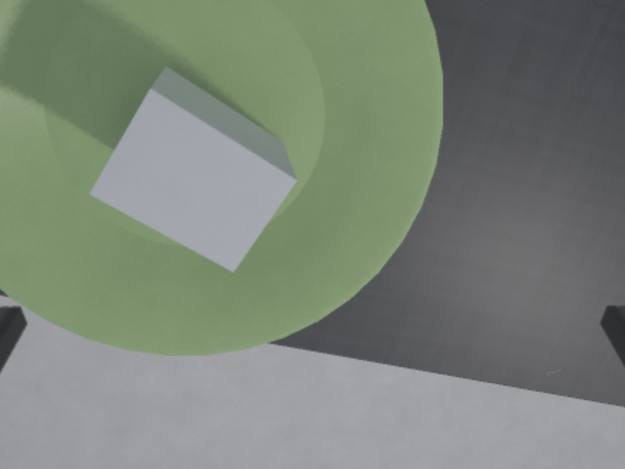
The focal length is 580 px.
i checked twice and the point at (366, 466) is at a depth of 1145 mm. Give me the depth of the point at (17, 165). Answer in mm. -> 199
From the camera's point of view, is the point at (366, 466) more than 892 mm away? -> yep
